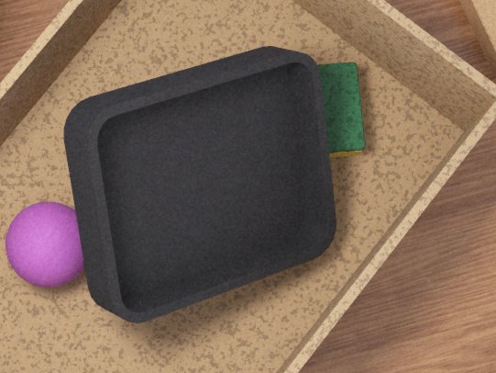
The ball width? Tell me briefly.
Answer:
Just about 6 cm.
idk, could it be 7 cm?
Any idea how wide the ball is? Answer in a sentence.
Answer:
My estimate is 6 cm.
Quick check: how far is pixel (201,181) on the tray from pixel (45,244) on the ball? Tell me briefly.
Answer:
Approximately 13 cm.
